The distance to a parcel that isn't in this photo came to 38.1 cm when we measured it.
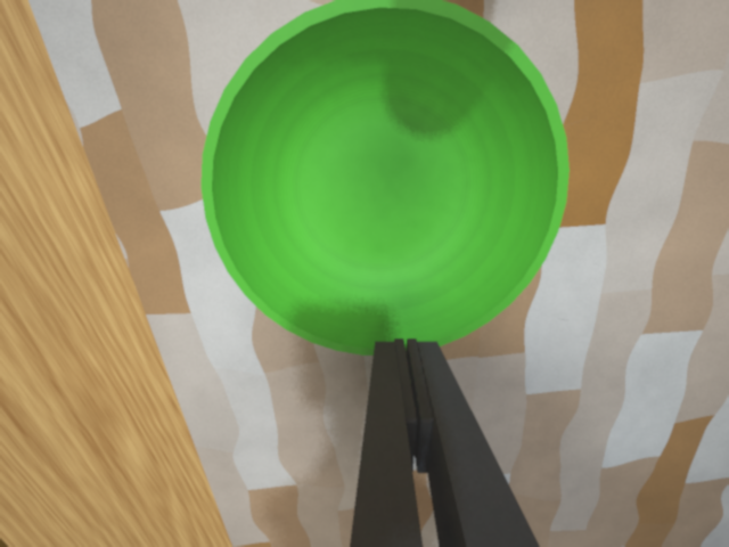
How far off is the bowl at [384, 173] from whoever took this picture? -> Close to 13.4 cm.
